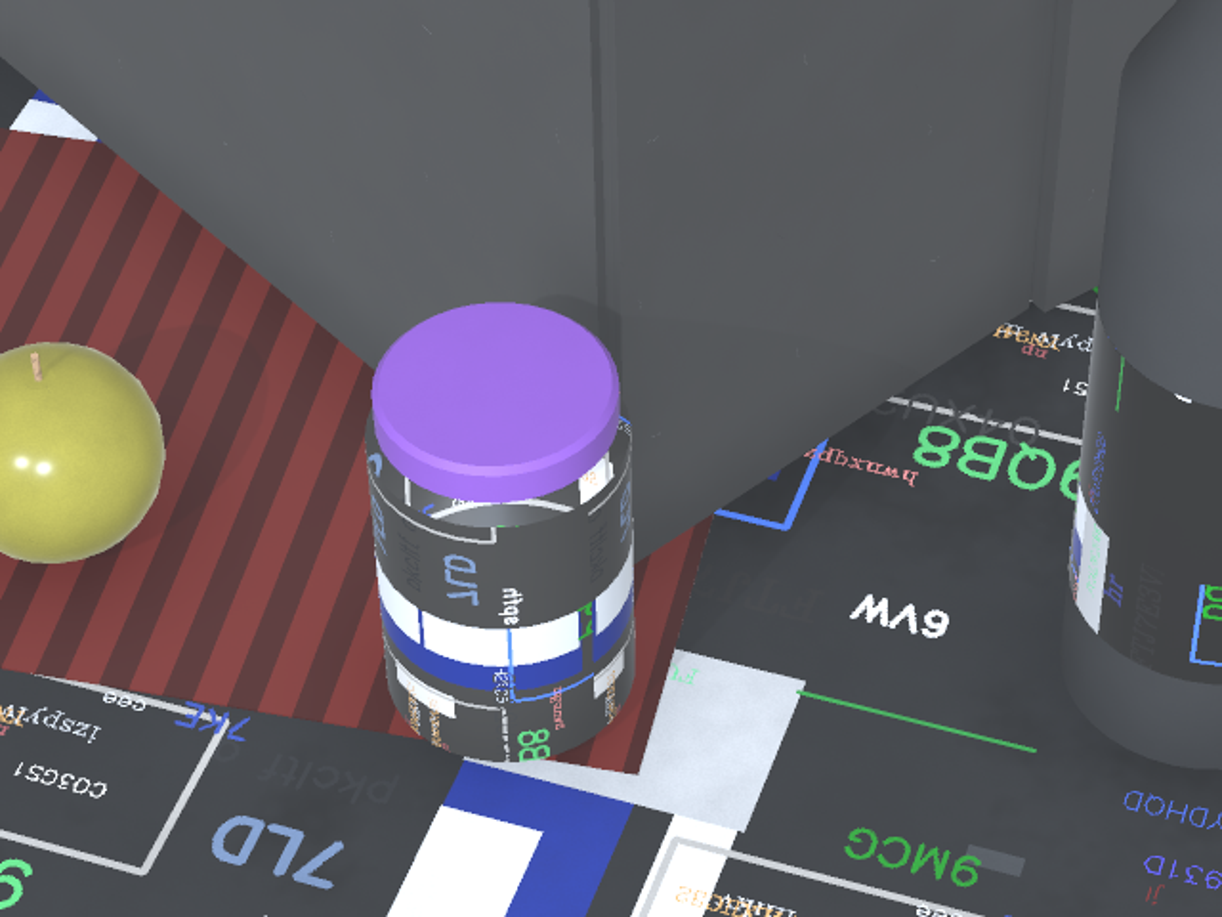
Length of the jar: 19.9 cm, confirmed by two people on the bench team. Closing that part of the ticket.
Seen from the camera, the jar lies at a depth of 145.6 cm.
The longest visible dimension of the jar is 19.9 cm.
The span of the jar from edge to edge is 10.5 cm.
